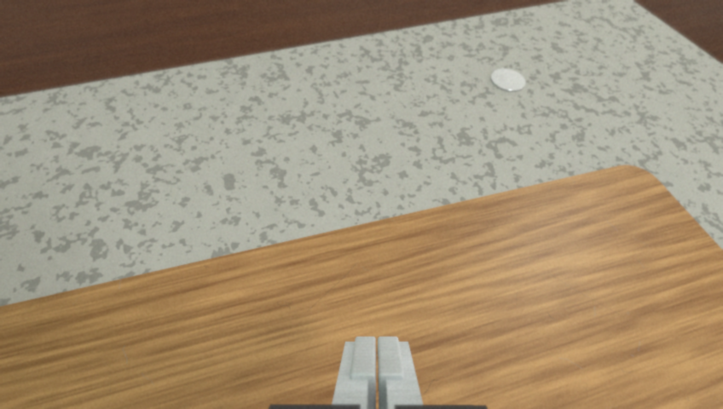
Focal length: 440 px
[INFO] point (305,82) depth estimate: 31 cm
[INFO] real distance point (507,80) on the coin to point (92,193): 28 cm
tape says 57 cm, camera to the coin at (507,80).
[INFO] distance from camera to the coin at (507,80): 57 cm
